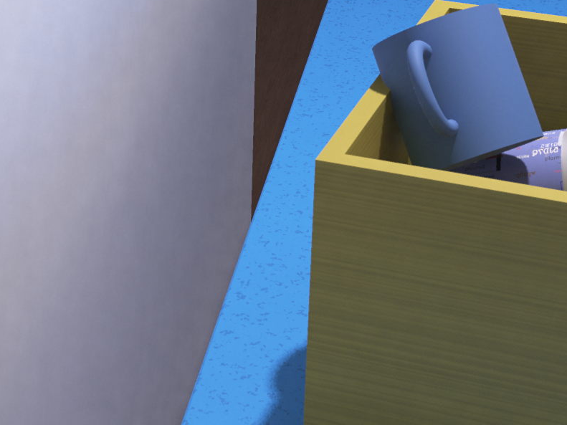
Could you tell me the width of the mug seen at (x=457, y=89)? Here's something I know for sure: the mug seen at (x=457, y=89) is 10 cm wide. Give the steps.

Actual span ≈ 10.0 cm (as stated)
No estimate is needed, so the answer is 10.0 cm.
